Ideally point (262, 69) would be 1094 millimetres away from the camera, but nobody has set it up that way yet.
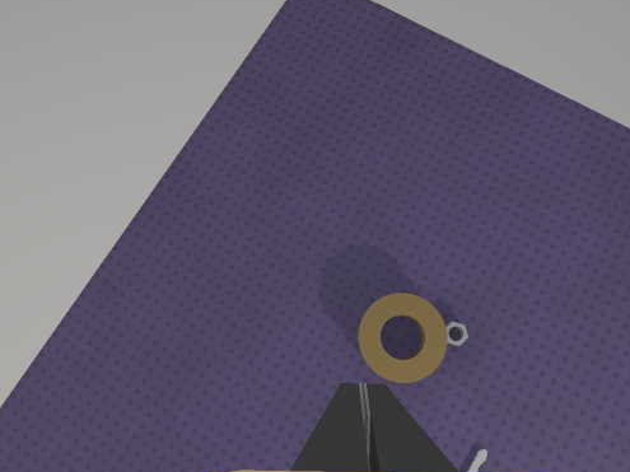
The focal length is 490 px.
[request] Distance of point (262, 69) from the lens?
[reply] approximately 428 millimetres
